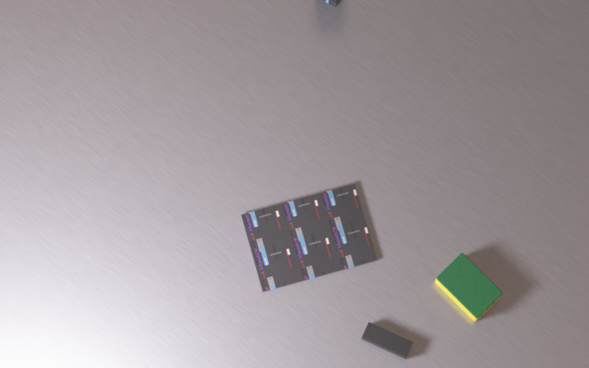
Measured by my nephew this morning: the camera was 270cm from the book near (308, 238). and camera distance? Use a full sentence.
The book near (308, 238) sits 270cm from the camera.
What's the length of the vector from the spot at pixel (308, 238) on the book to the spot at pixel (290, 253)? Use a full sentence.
Going straight from the spot at pixel (308, 238) on the book to the spot at pixel (290, 253) covers 4cm.
